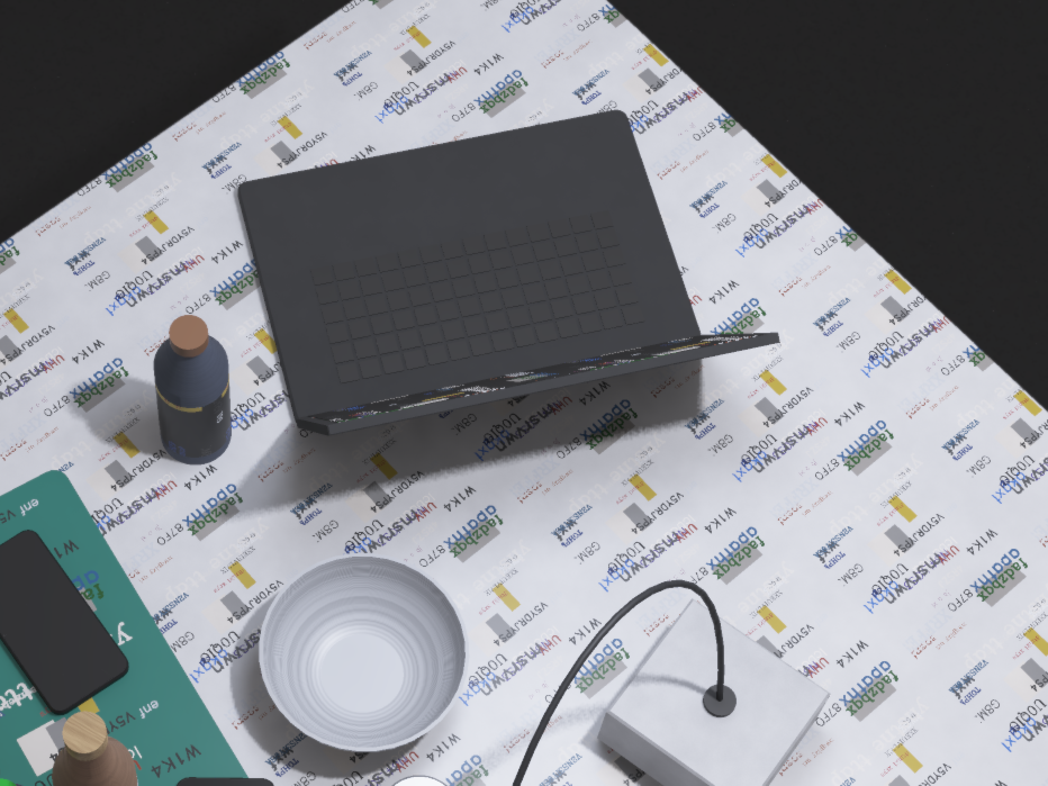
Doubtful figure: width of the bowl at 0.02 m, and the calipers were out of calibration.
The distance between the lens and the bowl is 1.99 m.
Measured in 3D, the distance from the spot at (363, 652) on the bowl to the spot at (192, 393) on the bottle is 0.25 m.
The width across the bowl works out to 0.16 m.
